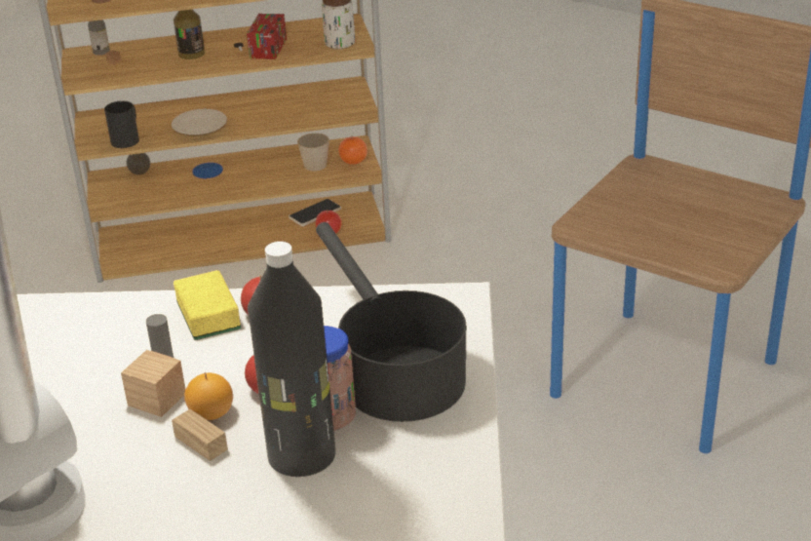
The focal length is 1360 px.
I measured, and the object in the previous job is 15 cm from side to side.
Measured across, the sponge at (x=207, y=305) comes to 8 cm.
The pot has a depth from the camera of 190 cm.
